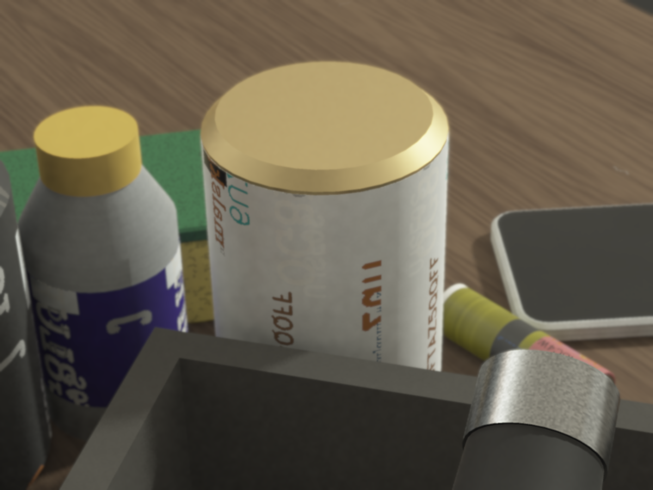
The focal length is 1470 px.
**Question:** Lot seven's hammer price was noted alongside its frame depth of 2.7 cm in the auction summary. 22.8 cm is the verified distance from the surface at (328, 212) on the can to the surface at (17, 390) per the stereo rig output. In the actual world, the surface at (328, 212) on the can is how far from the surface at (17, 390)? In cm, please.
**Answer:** 22.8

